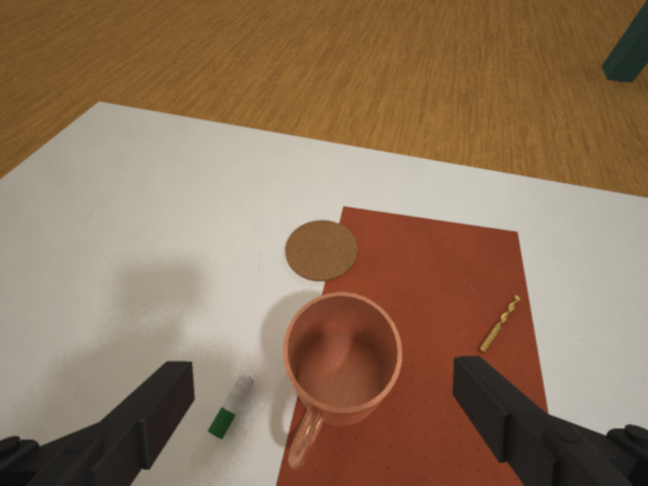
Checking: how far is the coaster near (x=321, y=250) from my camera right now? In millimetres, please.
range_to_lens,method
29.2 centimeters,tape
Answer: 292 mm
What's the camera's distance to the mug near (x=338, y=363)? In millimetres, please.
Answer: 233 mm
